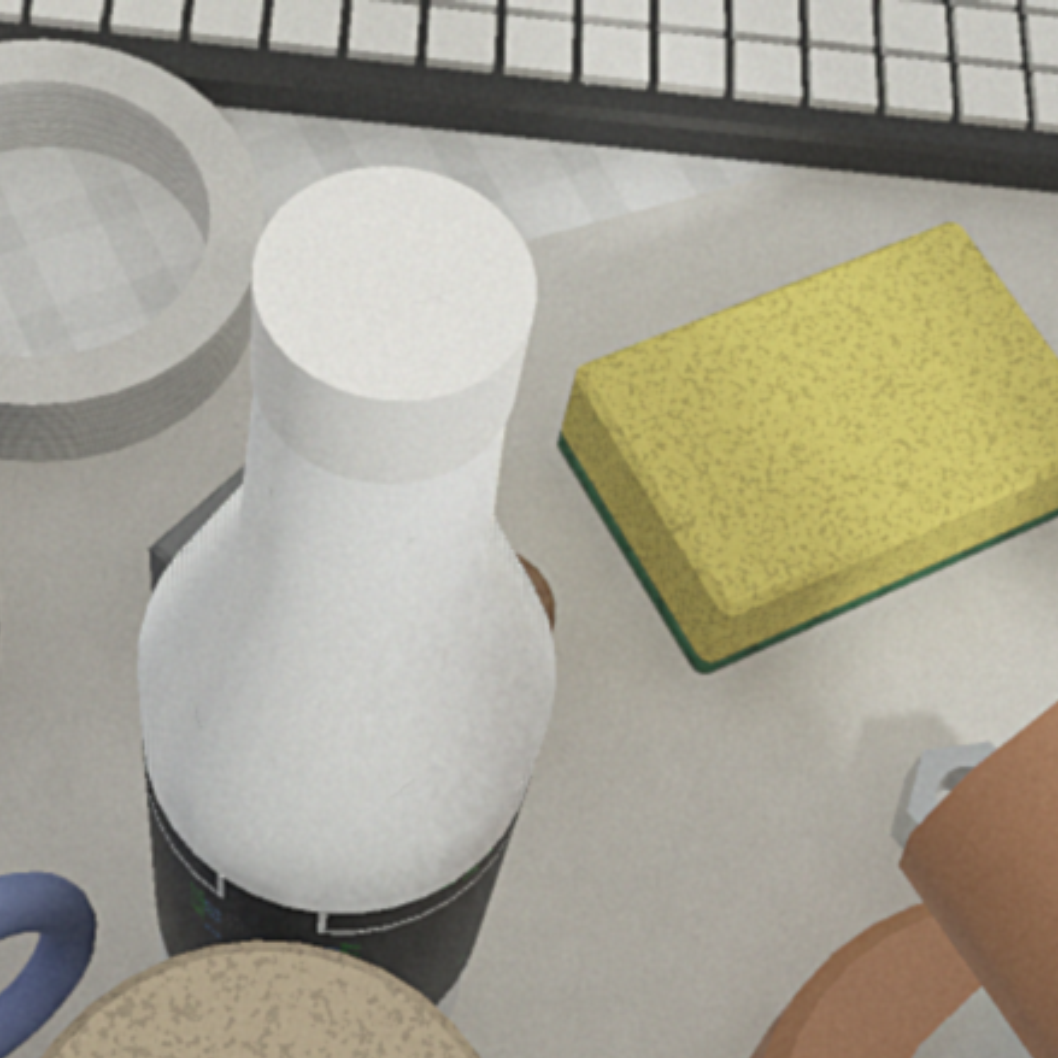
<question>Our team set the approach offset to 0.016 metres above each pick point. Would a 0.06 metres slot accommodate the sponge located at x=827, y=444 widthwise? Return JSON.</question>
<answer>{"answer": false}</answer>
